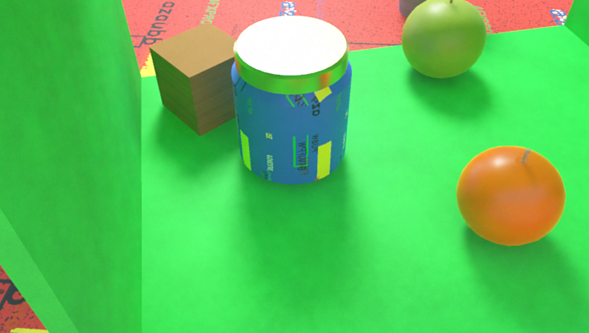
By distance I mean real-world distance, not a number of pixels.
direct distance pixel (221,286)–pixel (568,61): 0.39 meters
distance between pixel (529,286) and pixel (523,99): 0.19 meters
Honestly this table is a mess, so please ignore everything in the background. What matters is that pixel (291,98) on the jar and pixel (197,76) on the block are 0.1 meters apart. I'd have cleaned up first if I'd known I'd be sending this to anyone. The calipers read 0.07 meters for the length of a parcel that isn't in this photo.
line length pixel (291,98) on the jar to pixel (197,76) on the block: 0.1 meters
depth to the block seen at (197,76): 0.4 meters
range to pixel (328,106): 0.34 meters
